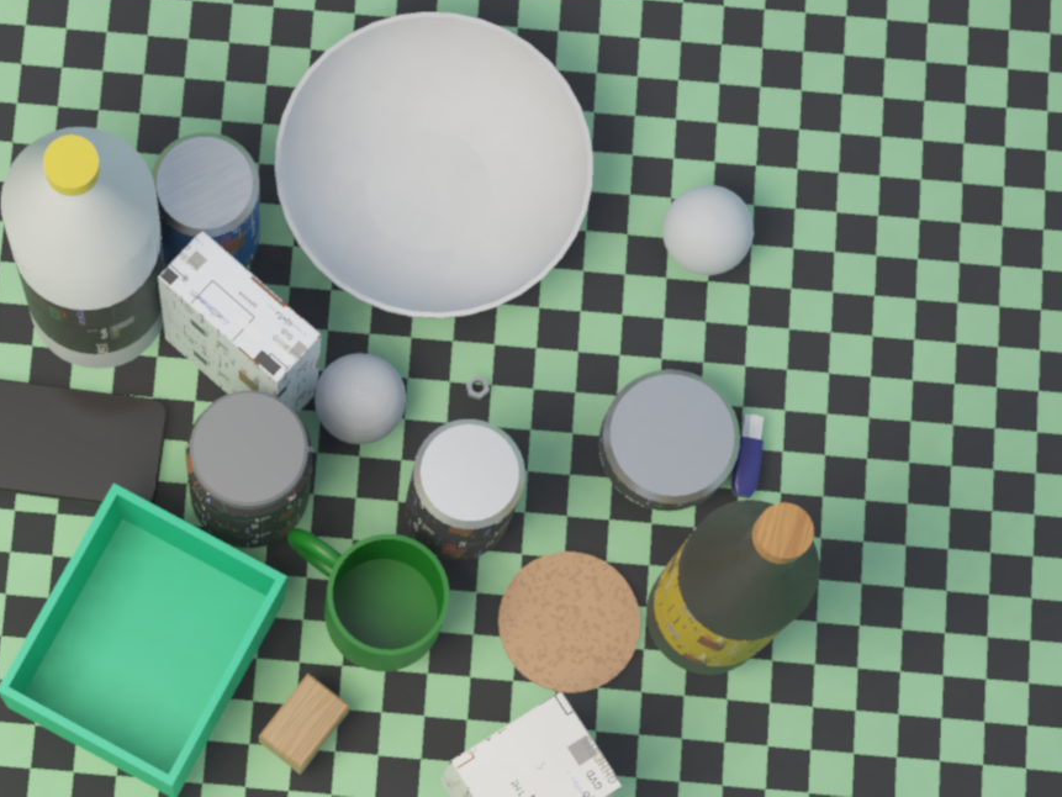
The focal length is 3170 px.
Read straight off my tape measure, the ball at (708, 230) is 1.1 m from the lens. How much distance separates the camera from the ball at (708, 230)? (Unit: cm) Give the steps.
Distance from the camera ~ 110.0 cm (given)
Answer: 110.0 cm
